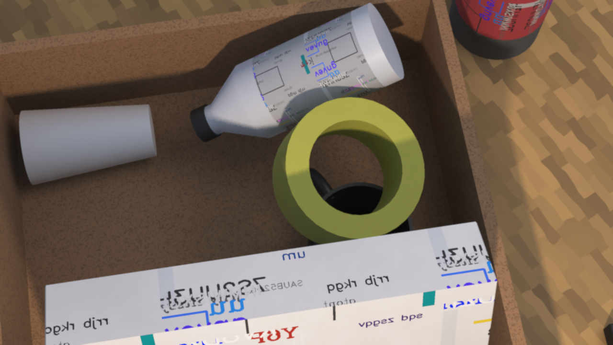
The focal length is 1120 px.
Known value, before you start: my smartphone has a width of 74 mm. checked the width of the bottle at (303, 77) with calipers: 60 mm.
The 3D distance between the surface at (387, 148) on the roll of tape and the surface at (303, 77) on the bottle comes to 88 mm.
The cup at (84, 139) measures 55 mm across.
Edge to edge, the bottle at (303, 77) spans 60 mm.
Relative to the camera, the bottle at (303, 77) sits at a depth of 894 mm.
